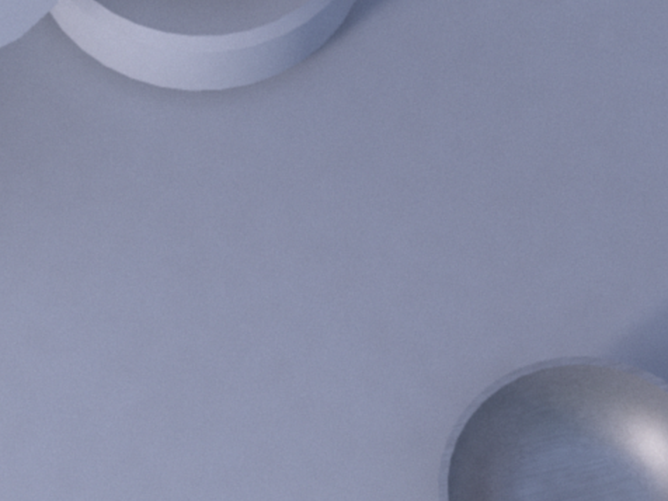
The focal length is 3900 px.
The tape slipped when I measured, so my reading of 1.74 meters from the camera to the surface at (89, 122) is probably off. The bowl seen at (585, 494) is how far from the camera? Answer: 1.29 meters
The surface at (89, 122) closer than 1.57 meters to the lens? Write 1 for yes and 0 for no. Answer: 1
